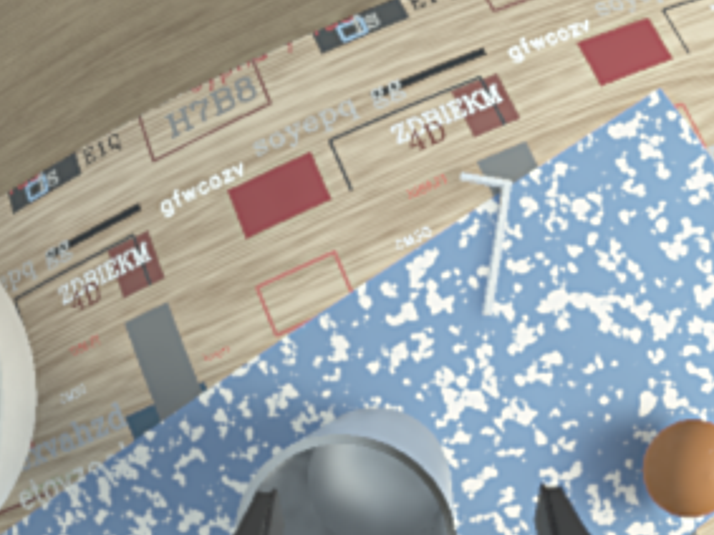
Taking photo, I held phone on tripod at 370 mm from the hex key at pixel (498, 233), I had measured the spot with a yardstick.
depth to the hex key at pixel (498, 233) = 370 mm
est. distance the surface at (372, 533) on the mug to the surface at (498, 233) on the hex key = 188 mm
